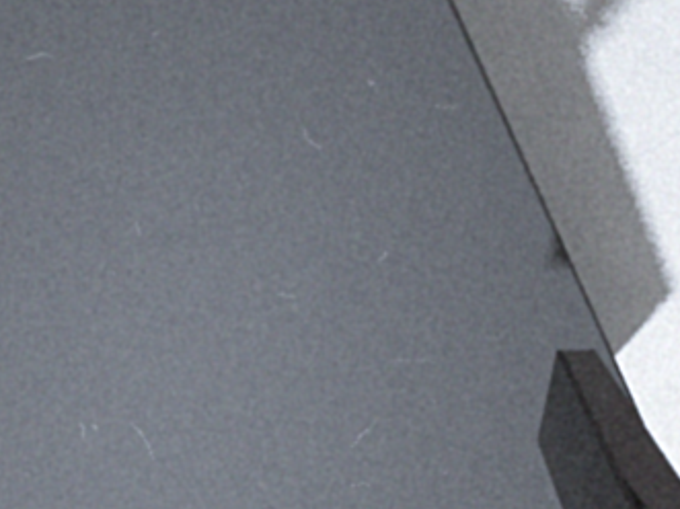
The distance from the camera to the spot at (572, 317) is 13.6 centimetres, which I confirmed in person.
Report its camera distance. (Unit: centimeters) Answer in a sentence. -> It's 13.6 centimetres.
